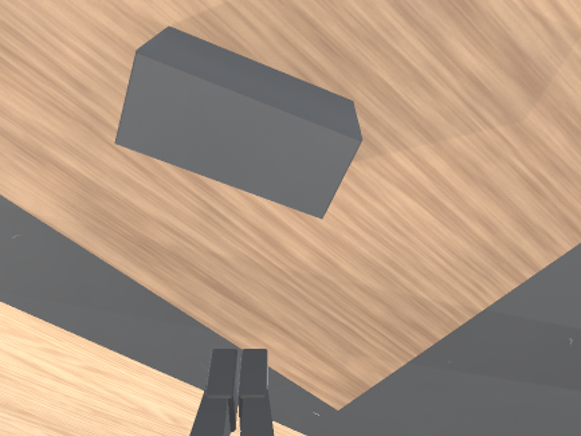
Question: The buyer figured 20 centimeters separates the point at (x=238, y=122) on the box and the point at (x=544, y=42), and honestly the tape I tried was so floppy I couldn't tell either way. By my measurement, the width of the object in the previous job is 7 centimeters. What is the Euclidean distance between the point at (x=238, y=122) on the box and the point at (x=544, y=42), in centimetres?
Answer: 15 centimeters

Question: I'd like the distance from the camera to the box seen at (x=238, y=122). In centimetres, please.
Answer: 20 centimeters

